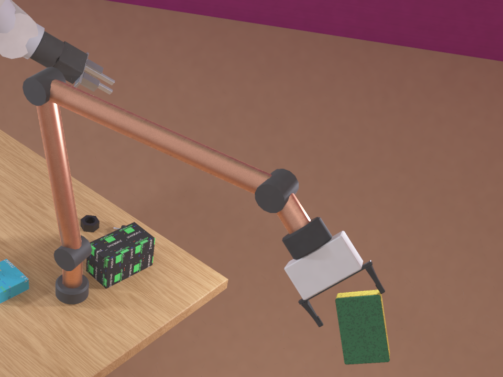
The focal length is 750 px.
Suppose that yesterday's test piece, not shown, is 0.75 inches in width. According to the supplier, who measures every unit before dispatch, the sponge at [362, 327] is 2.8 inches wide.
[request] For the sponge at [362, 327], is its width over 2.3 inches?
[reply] Yes.
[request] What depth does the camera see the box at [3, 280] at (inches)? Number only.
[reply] 60
